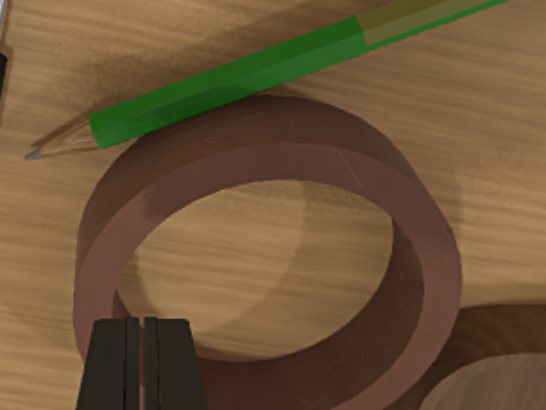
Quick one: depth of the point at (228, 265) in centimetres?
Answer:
The depth is 22 centimetres.
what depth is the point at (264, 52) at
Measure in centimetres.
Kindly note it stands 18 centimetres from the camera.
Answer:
18 centimetres, going by the figure you gave.
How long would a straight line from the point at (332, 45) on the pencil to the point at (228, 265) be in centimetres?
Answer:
It comes to 7 centimetres.
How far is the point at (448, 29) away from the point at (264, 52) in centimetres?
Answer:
Straight line: 4 centimetres.
